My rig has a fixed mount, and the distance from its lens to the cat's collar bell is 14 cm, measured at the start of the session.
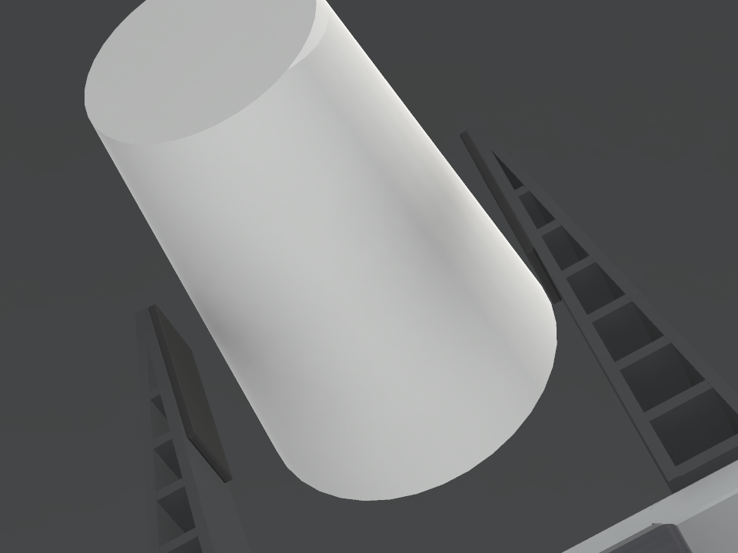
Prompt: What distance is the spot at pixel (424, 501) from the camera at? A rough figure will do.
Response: 171 cm

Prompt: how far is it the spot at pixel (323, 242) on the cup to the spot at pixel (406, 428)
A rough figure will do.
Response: 6 cm

